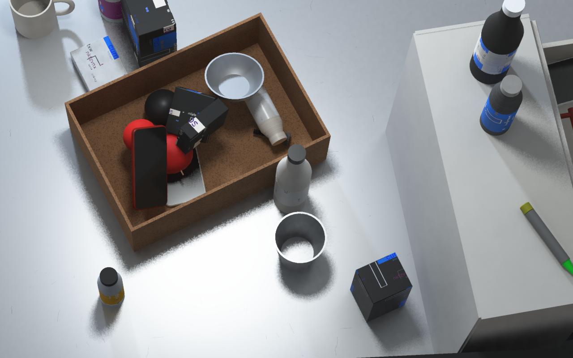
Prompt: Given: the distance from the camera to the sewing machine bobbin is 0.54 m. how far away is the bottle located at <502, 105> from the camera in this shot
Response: about 2.46 m

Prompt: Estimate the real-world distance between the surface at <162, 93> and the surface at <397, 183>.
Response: about 0.44 m

